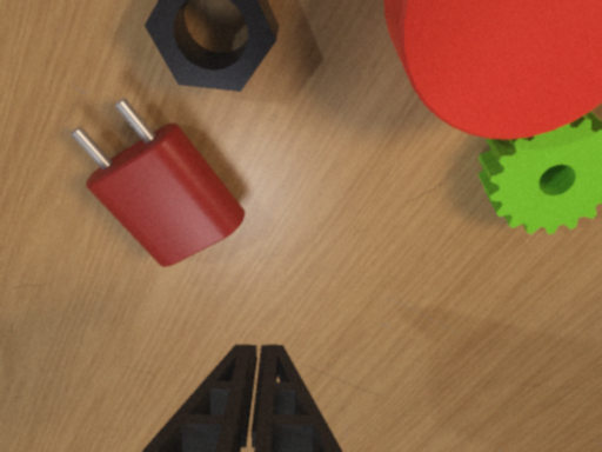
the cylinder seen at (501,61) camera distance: 139 mm
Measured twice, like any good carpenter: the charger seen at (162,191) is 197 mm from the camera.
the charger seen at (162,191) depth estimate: 197 mm
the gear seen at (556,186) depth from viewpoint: 202 mm
